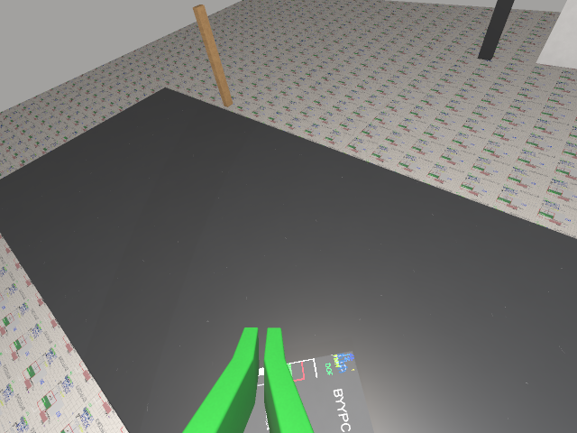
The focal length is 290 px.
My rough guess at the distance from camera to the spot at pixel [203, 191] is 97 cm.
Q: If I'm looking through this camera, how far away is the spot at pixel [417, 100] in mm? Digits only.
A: 2349
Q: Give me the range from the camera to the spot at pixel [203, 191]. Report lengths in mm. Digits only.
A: 666
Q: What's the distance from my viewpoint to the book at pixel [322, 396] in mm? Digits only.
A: 366
